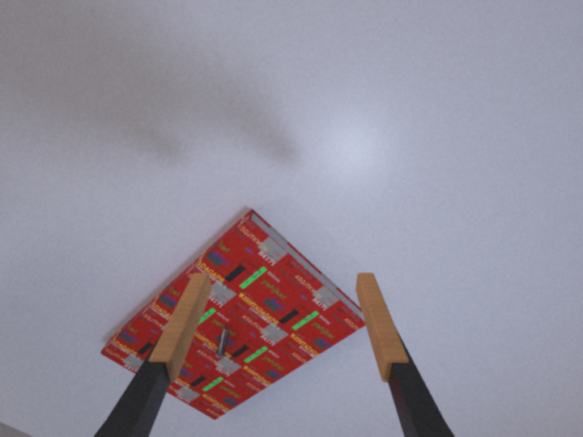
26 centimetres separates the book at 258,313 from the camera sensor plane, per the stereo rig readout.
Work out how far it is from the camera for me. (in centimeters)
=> 26 centimetres from the camera.
